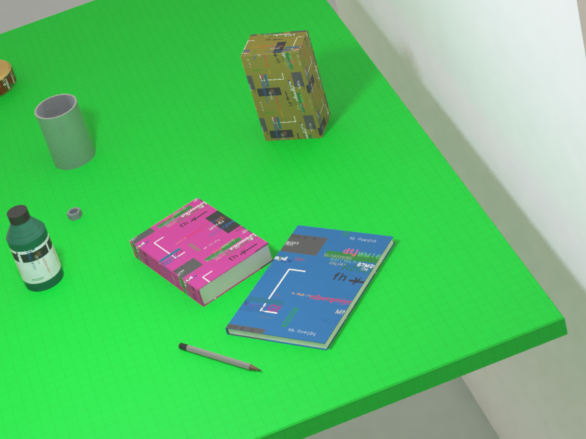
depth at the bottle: 2.32 meters
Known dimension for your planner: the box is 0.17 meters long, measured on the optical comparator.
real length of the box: 0.17 meters
